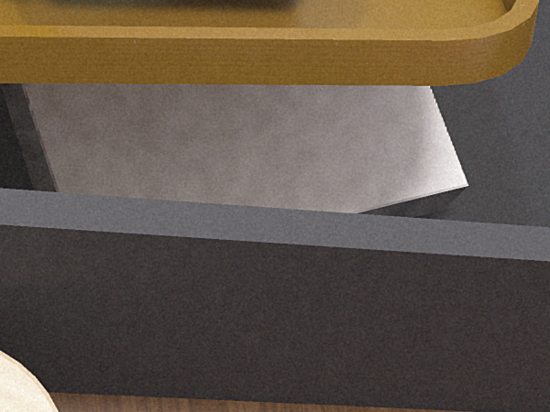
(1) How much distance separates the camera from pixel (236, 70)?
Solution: It's 64.7 cm away.
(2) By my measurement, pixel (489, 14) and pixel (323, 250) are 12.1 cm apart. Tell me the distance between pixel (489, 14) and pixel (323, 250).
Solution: Straight line: 12.1 cm.
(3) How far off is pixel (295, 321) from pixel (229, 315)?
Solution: It comes to 2.3 cm.
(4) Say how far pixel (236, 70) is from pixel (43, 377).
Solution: 15.4 cm
